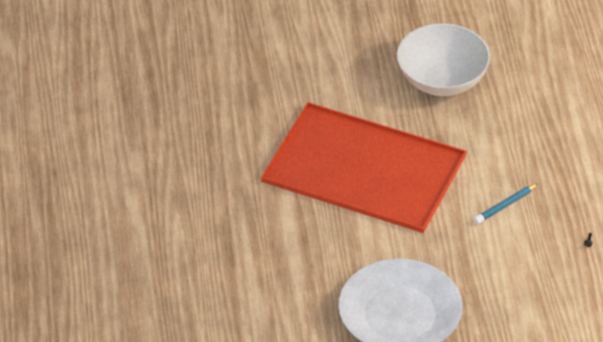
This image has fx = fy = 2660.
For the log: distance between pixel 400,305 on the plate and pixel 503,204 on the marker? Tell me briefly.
Looks like 0.29m.
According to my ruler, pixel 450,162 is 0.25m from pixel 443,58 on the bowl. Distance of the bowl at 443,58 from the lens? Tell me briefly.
That's 4.7m.
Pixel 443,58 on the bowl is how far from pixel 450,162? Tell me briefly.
According to the information above, 0.25m.
